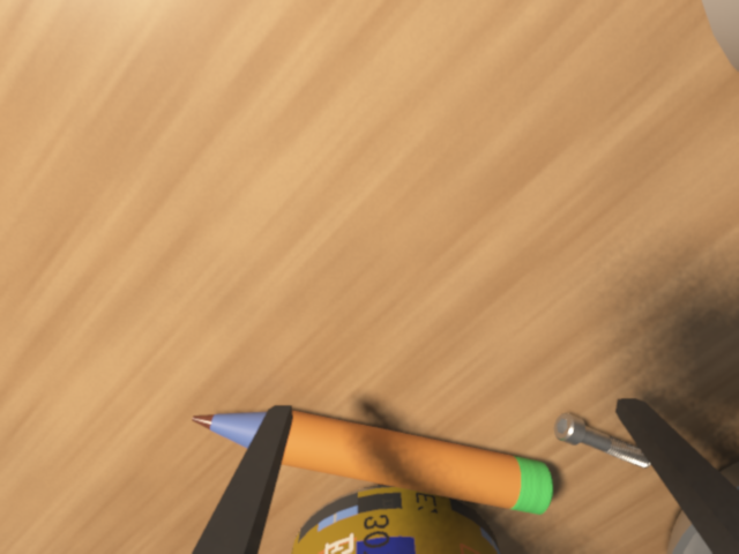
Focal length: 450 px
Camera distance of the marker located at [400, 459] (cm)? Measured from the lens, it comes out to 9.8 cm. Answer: 9.8
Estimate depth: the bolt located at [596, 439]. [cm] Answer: 10.2
